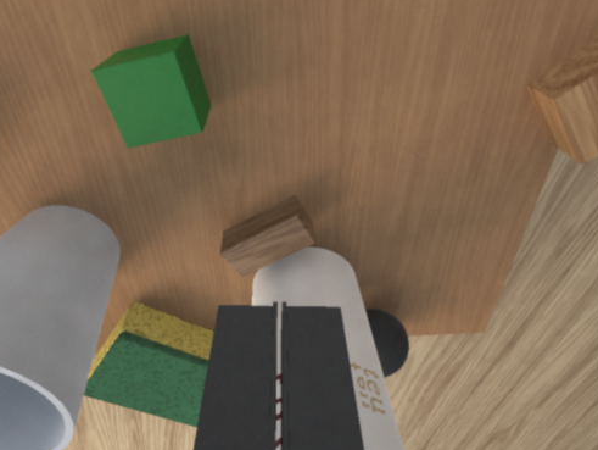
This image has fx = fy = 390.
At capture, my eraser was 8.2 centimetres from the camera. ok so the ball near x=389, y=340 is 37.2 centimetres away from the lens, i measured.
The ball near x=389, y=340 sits 37.2 centimetres from the camera.
